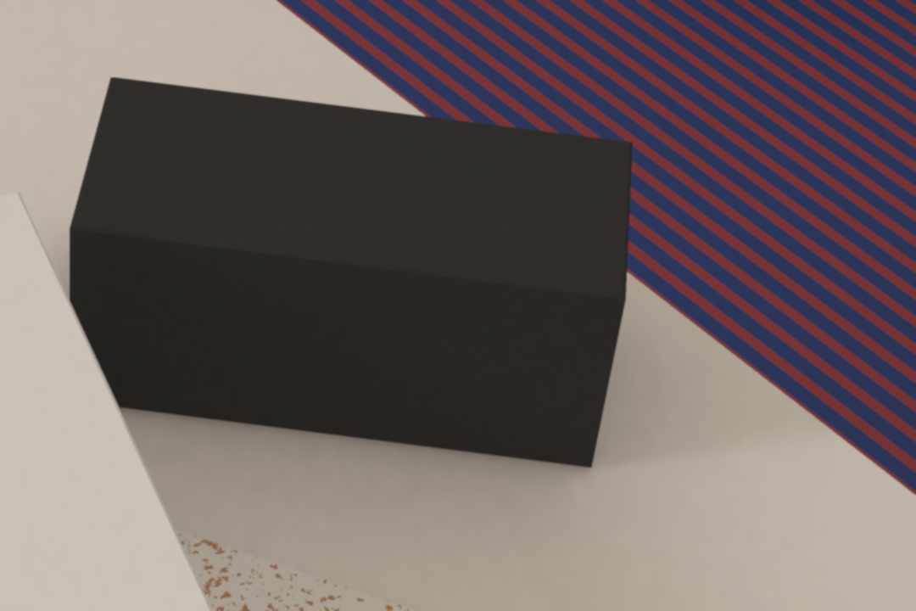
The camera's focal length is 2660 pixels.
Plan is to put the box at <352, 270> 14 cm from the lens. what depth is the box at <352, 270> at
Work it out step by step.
Physical size ≈ 8.3 cm
Endpoints: (326, 433), (367, 109)
Size in the image = sqrt((367 - 326)^2 + (433 - 109)^2) = 327 px
Depth = focal length * physical size / size in the image = 2660 * 8.3 / 327 = 67.5 cm
